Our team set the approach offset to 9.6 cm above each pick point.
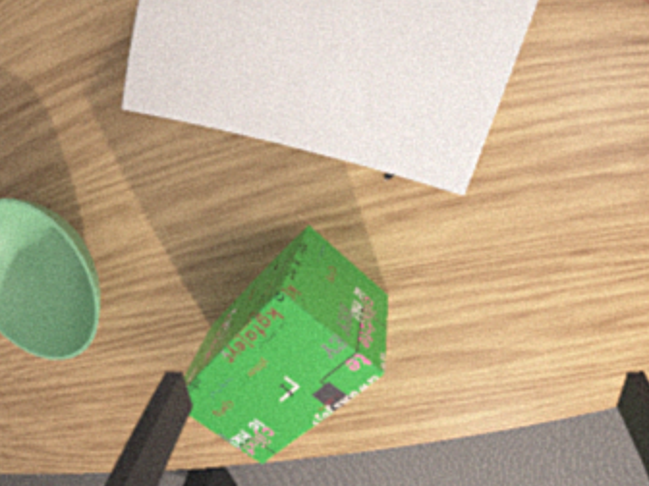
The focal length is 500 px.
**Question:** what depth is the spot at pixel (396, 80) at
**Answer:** 21.5 cm

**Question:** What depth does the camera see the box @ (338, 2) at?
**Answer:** 20.5 cm

